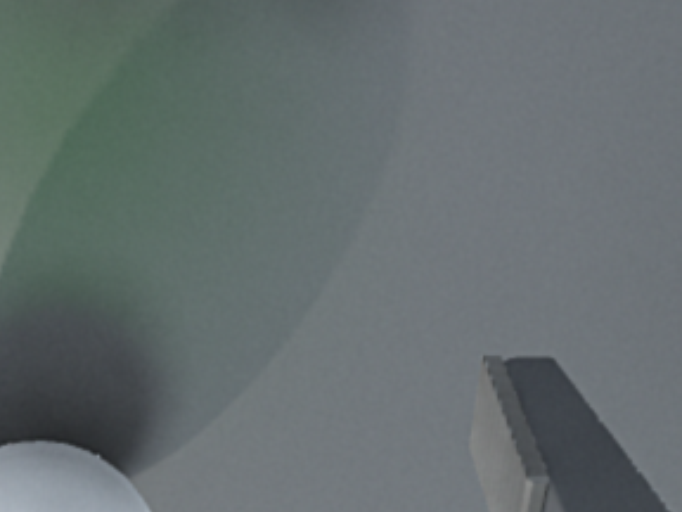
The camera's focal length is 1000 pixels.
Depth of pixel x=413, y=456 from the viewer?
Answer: The distance between the lens and pixel x=413, y=456 is 245 millimeters.
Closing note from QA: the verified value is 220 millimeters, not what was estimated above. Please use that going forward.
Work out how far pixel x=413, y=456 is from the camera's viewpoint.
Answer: Pixel x=413, y=456 is at a depth of 220 millimeters.
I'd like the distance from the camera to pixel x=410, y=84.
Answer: The camera sees pixel x=410, y=84 at a depth of 167 millimeters.
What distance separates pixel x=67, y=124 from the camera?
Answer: Pixel x=67, y=124 is at a depth of 162 millimeters.
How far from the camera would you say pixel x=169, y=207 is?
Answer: The distance from the camera to pixel x=169, y=207 is 175 millimeters.
